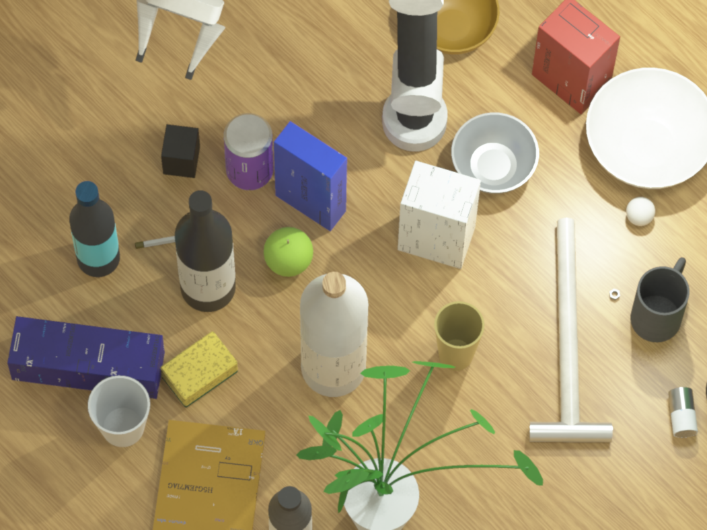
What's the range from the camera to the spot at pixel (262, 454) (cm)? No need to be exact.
roughly 428 cm
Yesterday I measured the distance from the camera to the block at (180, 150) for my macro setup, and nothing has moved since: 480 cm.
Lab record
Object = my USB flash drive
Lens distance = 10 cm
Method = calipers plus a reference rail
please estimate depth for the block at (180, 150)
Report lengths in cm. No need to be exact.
480 cm
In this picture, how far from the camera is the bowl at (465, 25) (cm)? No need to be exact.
roughly 496 cm
